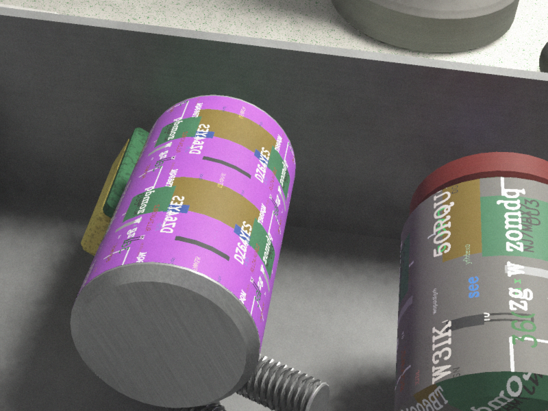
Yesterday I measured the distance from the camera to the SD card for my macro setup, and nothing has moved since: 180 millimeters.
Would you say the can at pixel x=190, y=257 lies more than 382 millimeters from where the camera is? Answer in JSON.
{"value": false}
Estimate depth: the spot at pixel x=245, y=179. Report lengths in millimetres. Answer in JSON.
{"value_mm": 371}
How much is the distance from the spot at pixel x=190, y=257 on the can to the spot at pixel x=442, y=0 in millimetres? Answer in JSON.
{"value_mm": 416}
